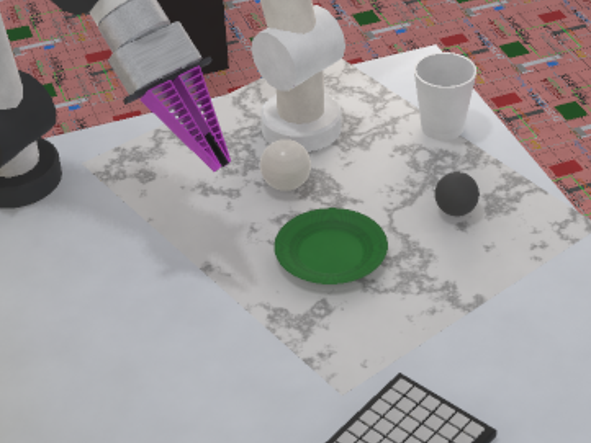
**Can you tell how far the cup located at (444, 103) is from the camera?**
Looks like 5.7 ft.

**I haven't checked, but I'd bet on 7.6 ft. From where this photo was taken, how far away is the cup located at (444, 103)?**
Its depth is about 5.7 ft.

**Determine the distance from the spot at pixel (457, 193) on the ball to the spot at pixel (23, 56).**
Around 6.6 ft, point to point.

